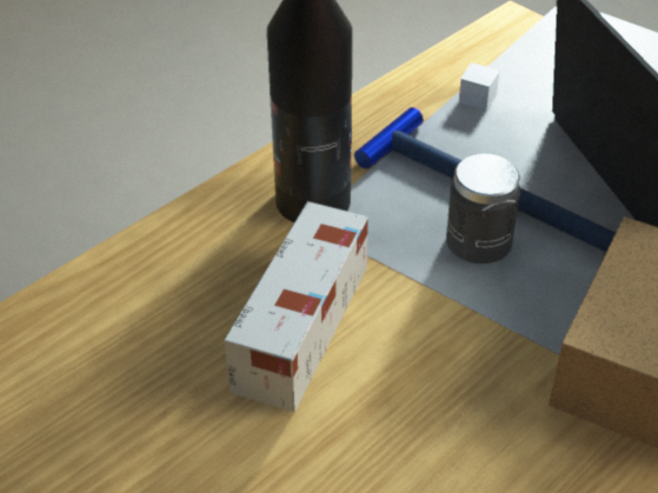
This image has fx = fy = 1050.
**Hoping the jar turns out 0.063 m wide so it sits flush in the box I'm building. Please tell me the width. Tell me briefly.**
Something like 0.072 m.

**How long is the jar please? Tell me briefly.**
About 0.118 m, I think.

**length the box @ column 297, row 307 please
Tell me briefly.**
Around 0.218 m, longest side.

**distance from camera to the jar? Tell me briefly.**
Roughly 1.1 m from the viewpoint.

